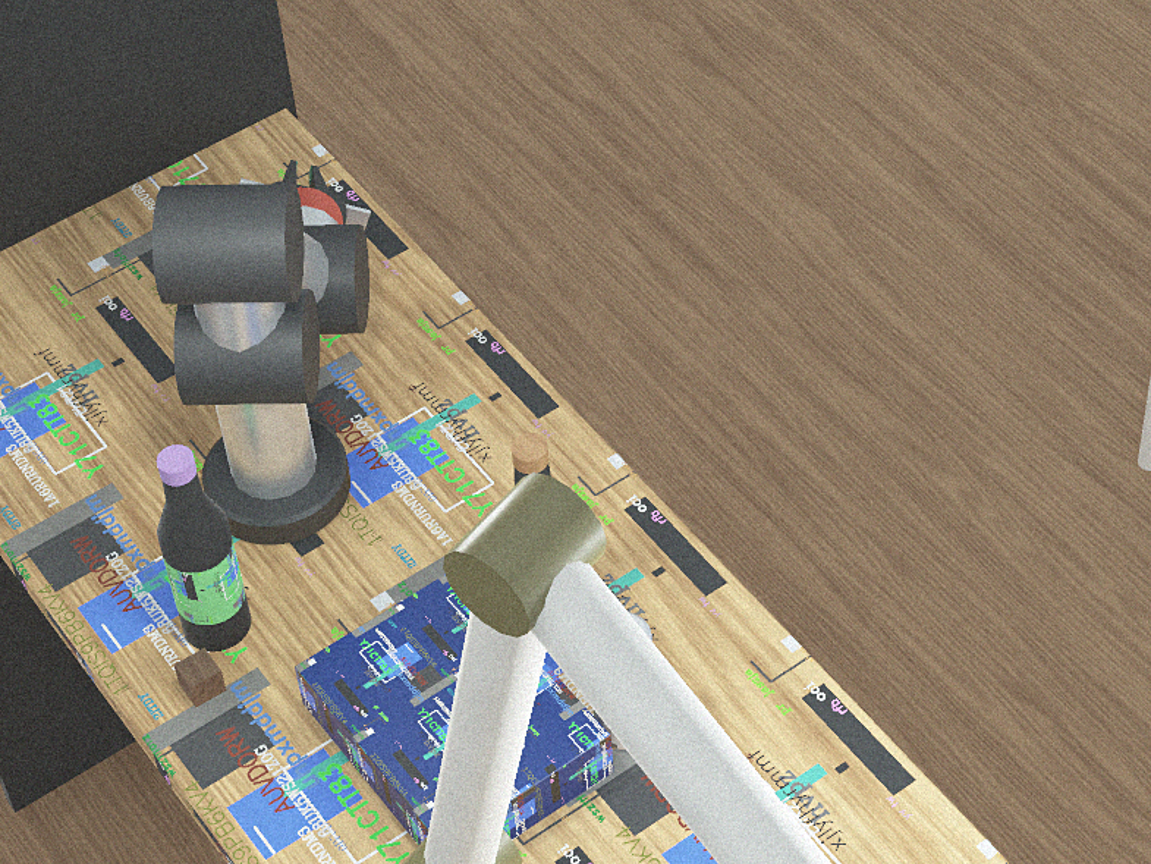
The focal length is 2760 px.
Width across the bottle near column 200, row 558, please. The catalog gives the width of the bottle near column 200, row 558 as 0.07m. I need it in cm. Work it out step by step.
Real size ≈ 7.0 cm (from the question)
There's nothing to calculate: the width is 7.0 cm.
